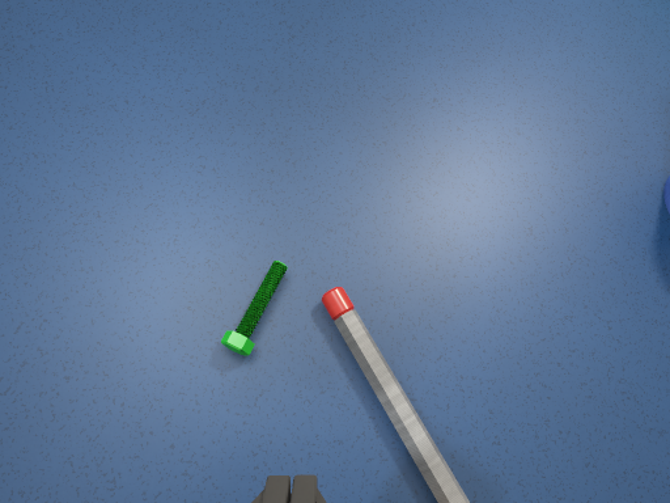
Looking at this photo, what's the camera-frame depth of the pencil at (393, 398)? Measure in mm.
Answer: approximately 153 millimetres
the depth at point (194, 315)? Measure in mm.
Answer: approximately 163 millimetres
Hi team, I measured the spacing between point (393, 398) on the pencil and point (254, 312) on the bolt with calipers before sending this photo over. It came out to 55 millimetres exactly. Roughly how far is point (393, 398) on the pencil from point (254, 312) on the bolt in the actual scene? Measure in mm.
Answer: 55 millimetres
